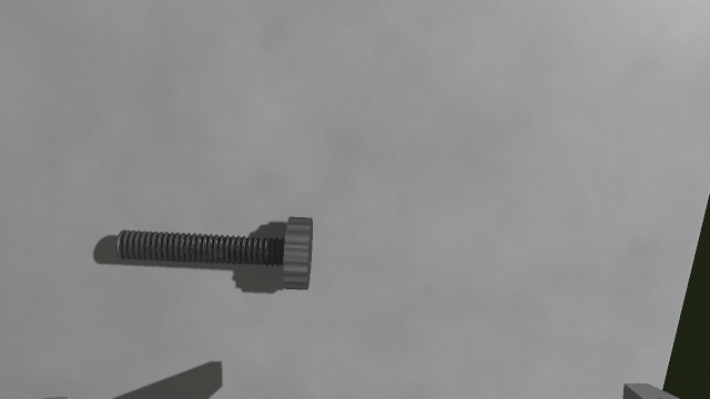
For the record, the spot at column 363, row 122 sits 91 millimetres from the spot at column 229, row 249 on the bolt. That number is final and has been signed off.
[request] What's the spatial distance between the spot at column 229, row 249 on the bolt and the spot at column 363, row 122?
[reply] Straight line: 91 millimetres.
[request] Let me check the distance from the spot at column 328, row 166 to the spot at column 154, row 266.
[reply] I get 107 millimetres.
